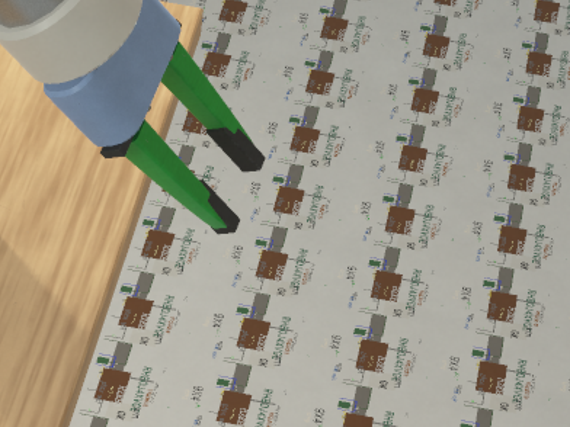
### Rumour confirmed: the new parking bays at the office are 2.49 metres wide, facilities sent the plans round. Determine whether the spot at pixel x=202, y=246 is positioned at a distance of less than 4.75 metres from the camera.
Yes

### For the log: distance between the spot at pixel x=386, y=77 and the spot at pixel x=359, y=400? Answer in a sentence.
As the crow flies, the spot at pixel x=386, y=77 to the spot at pixel x=359, y=400 is 0.74 metres.

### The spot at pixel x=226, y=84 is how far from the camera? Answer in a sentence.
The spot at pixel x=226, y=84 is at a depth of 4.08 metres.

